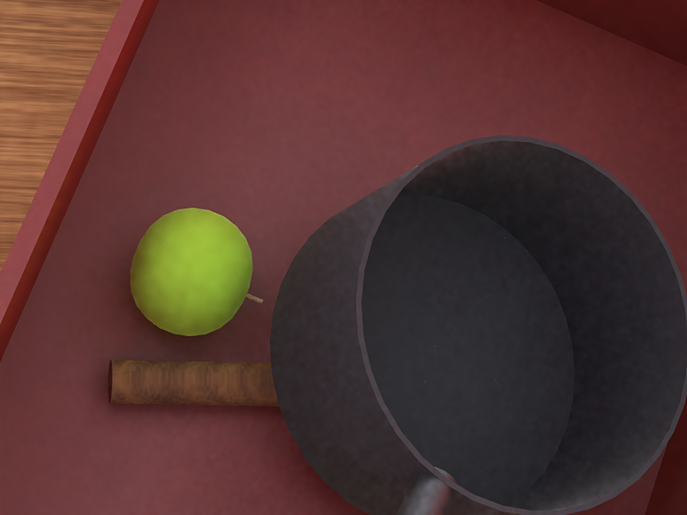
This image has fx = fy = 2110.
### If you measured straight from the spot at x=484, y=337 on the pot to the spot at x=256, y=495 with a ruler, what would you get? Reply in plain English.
approx 0.157 metres

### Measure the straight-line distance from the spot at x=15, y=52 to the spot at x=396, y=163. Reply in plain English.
I'd say 0.235 metres.

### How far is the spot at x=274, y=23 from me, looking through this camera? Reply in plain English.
1.275 metres or so.

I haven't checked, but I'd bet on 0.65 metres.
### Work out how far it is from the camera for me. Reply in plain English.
Roughly 1.275 metres.

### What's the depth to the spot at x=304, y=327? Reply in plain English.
It's roughly 1.105 metres from the lens.

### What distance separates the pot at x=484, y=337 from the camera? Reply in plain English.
I'd say 1.202 metres.

